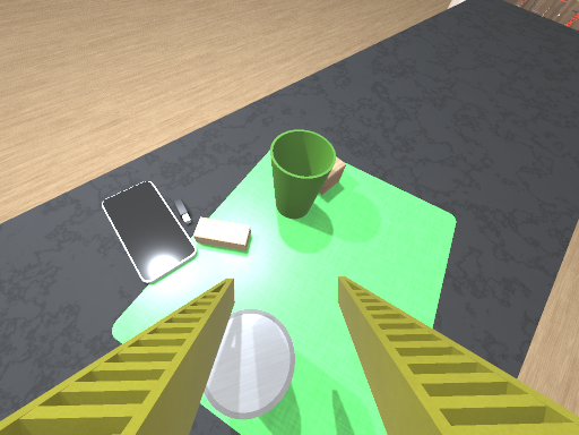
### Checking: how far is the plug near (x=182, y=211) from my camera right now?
341 millimeters.

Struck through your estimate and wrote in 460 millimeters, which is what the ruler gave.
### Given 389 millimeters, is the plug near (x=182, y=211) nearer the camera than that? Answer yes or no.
No.

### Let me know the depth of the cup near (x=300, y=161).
458 millimeters.

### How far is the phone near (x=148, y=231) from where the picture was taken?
435 millimeters.

